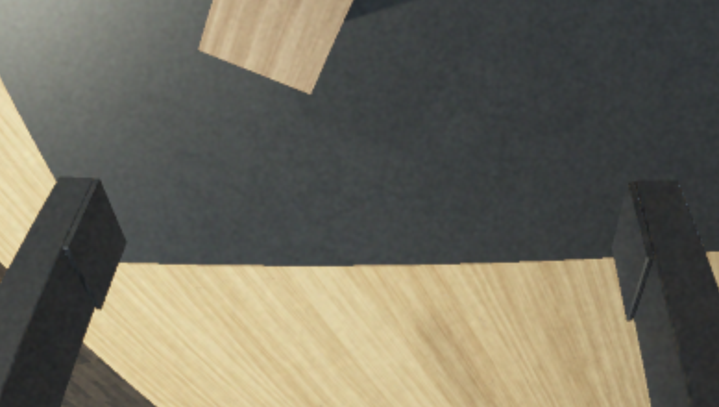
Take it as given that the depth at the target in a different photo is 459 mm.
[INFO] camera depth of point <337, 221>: 254 mm
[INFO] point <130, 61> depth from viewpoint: 216 mm
